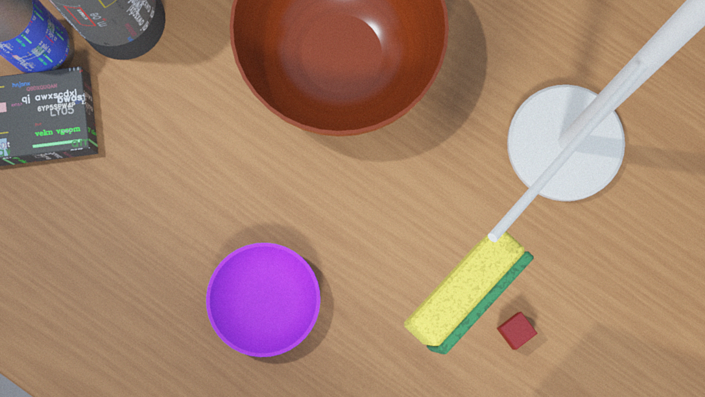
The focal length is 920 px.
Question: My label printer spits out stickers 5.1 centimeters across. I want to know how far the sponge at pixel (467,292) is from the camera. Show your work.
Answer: Physical size ~ 7.6 cm
Opposite edges: (421, 341), (516, 239)
Apparent size = sqrt((516 - 421)**2 + (341 - 239)**2) = 139 px
Distance = focal length * physical size / apparent size = 920 * 7.6 / 139 = 50.3 cm
